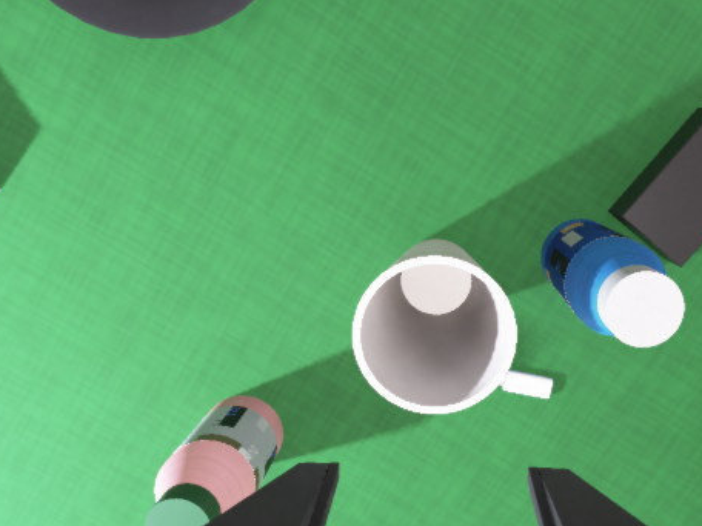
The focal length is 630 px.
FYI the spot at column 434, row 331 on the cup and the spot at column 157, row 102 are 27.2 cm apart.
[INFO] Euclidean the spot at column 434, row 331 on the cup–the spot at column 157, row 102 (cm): 27.2
